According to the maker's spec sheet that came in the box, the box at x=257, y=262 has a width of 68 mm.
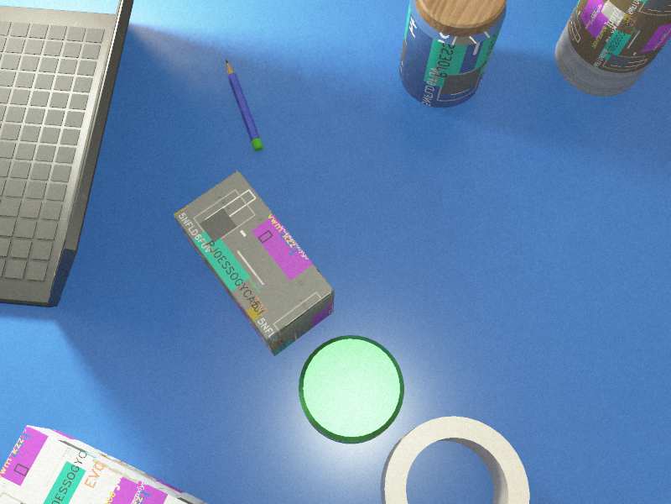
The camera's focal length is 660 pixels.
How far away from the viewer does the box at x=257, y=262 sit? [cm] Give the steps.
Actual span ~ 6.8 cm (your figure)
Edges: (222, 286), (290, 235)
Apparent span = sqrt((290 - 222)**2 + (286 - 235)**2) = 85 px
Depth = focal length * actual span / apparent span = 660 * 6.8 / 85 = 52.8 cm
